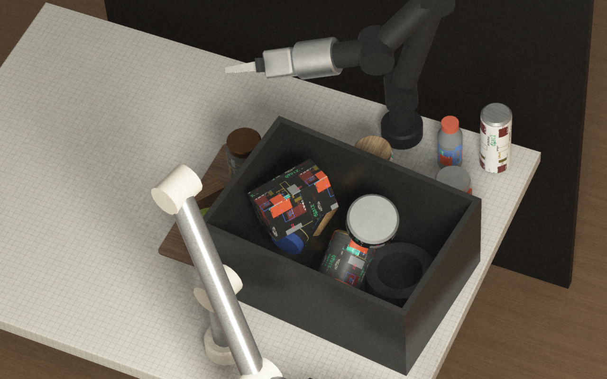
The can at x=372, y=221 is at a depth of 3.4 m.
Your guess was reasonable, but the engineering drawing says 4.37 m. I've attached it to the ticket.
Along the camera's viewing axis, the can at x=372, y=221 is 4.37 m out.
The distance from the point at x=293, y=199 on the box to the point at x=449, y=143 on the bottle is 0.44 m.
